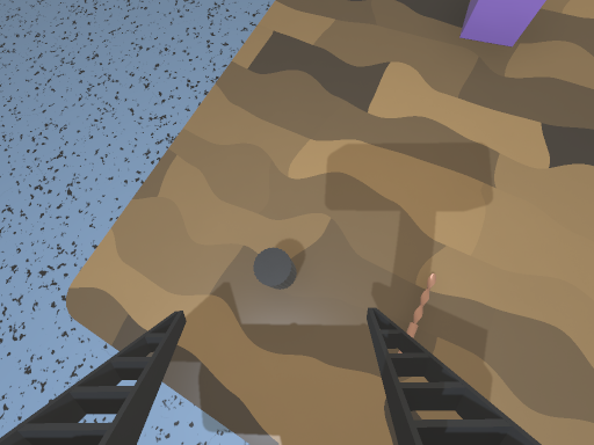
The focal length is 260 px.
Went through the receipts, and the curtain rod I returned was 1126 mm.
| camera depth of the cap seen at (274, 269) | 136 mm |
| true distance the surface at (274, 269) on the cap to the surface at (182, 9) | 269 mm |
